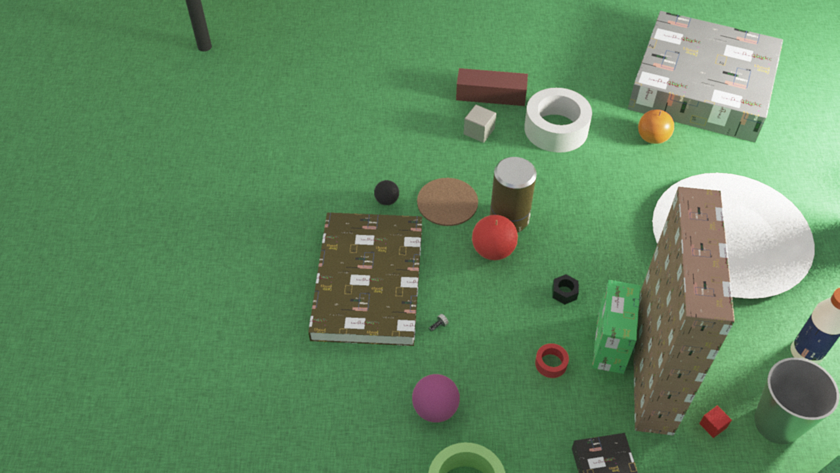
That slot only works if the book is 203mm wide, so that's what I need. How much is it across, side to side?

158mm

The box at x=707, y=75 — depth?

1581mm

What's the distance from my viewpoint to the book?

1353mm

